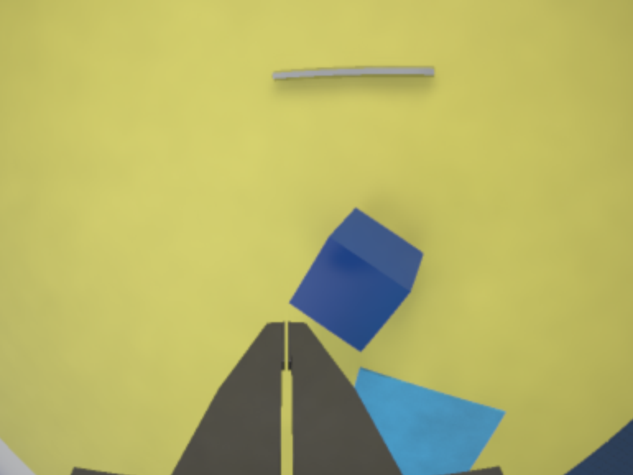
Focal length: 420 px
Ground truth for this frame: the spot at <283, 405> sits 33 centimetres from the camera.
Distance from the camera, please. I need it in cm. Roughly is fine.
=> 33 centimetres
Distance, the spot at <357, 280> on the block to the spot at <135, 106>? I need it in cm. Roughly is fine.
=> ~20 centimetres
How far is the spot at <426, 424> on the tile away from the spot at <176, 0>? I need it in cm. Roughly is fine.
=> ~34 centimetres
